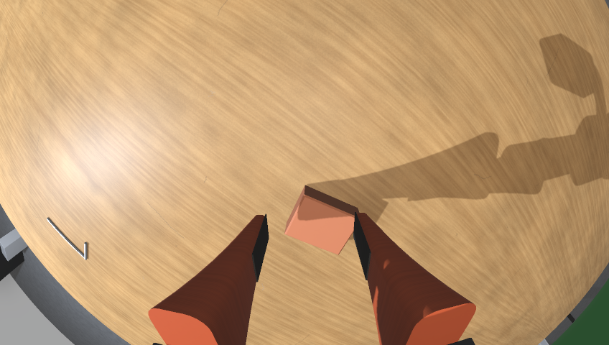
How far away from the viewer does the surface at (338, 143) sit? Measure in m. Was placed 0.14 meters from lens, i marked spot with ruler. 0.14 meters
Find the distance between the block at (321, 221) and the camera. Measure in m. 0.137 meters
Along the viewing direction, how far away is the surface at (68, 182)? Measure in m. 0.157 meters
